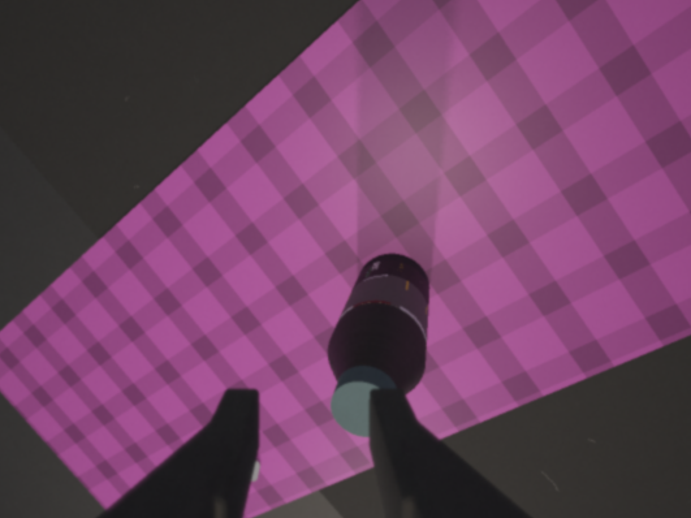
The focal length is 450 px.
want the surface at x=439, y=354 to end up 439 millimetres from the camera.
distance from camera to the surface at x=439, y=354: 353 millimetres.
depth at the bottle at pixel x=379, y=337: 230 millimetres.
